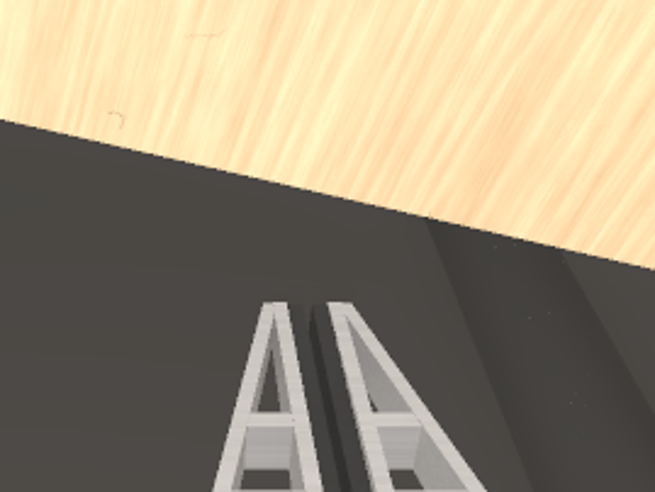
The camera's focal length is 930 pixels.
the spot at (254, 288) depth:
54.7 cm
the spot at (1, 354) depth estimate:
45.9 cm
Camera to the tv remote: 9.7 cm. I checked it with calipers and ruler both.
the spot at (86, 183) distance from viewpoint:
58.6 cm
